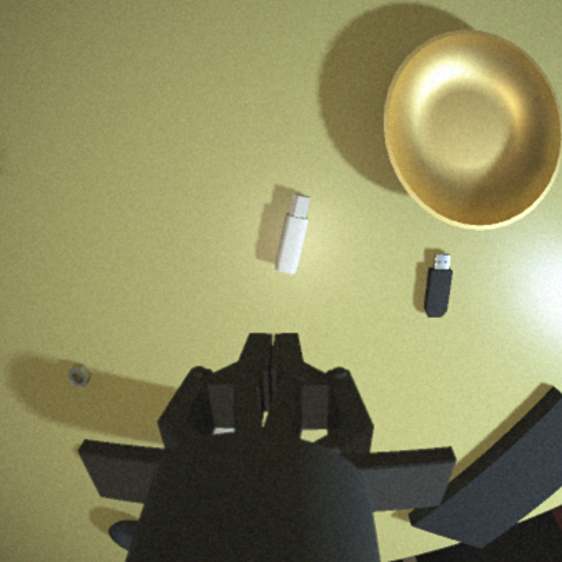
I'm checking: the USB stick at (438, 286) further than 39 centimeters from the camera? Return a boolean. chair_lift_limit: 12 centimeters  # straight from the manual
False
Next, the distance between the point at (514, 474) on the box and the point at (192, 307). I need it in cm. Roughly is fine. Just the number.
38
